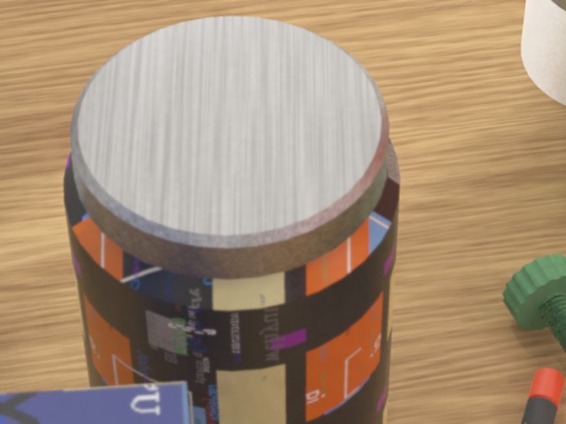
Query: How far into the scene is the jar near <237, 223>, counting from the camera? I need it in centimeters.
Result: 42.8
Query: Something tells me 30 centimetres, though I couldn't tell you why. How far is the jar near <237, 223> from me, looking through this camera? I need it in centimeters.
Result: 42.8
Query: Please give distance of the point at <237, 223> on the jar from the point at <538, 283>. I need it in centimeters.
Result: 16.5
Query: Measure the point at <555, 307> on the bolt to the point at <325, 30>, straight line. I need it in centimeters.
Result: 15.1
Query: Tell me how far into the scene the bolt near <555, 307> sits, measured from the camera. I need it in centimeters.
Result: 57.2
